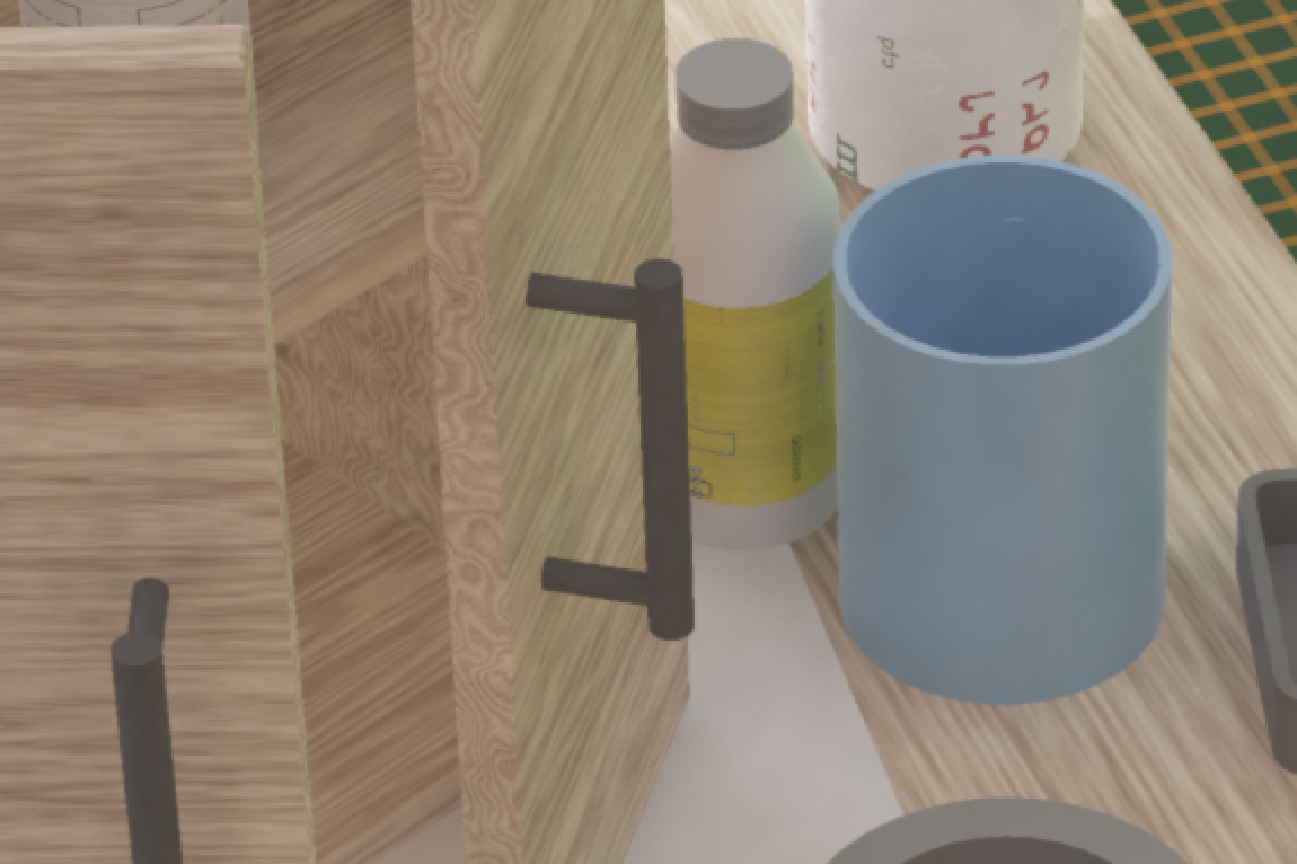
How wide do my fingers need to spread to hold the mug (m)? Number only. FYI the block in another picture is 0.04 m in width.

0.08

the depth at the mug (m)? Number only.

1.8

